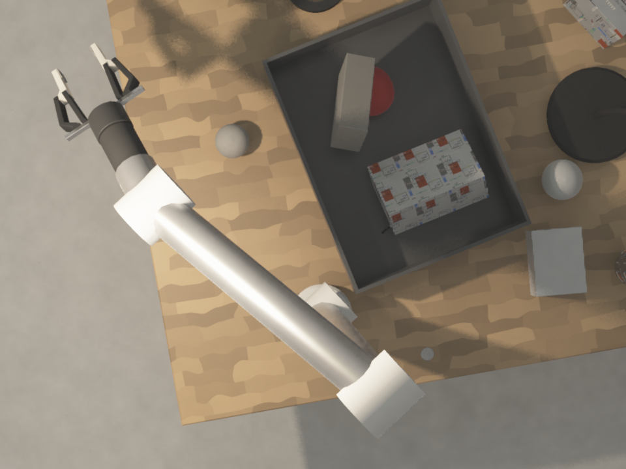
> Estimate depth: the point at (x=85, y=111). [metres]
roughly 3.21m
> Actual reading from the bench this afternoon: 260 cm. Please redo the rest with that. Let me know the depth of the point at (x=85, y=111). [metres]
2.6m
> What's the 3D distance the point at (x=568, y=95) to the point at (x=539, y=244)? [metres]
roughly 0.21m
